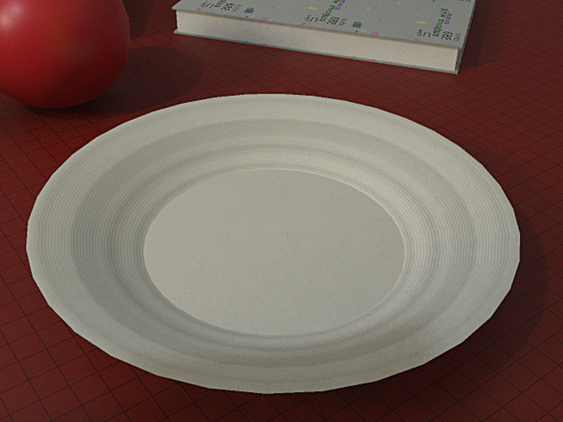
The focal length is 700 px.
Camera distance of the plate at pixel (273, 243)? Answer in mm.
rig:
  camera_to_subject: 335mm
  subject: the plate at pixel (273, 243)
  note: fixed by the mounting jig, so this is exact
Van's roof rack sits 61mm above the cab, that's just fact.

335mm

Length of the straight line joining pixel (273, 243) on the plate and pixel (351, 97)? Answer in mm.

171mm

